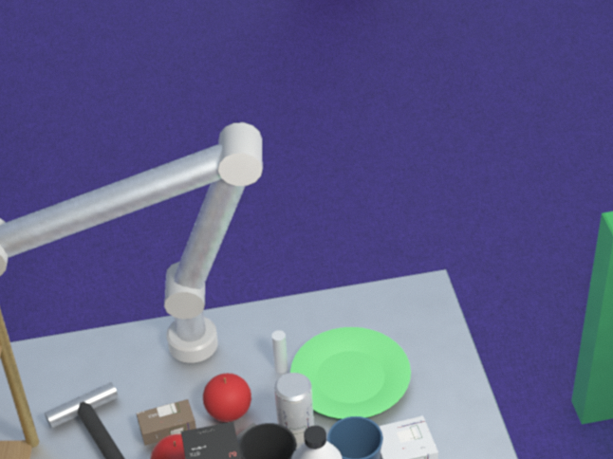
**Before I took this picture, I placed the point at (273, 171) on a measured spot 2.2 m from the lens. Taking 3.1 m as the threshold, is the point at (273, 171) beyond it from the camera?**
No.

